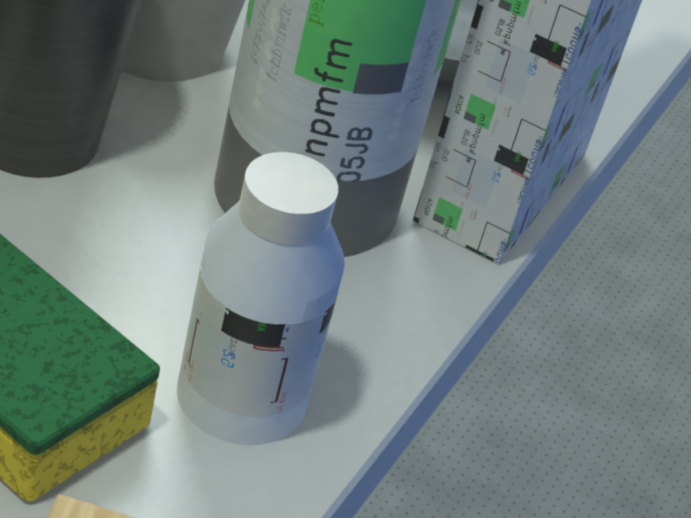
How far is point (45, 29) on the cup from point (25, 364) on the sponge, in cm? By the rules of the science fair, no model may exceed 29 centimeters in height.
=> 13 centimeters
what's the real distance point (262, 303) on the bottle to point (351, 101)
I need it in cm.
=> 10.5 centimeters
